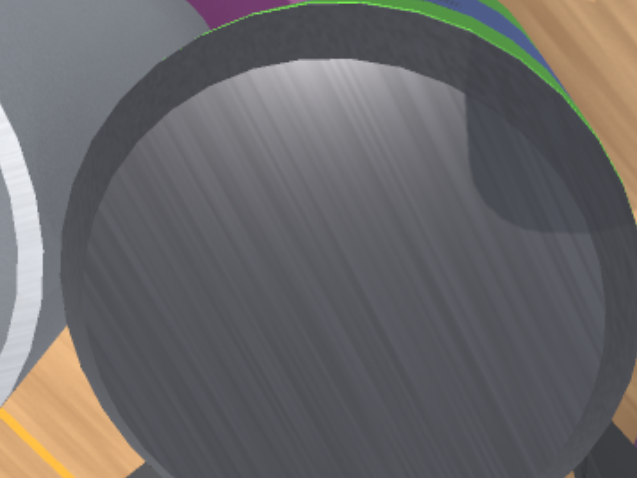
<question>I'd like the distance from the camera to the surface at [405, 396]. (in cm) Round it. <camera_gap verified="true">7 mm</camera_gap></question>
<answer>That 7 mm doesn't fit this picture. I'd estimate 7 centimeters.</answer>
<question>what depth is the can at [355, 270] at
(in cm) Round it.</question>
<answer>7 centimeters.</answer>
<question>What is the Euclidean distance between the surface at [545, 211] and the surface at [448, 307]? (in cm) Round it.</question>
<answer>1 centimeter.</answer>
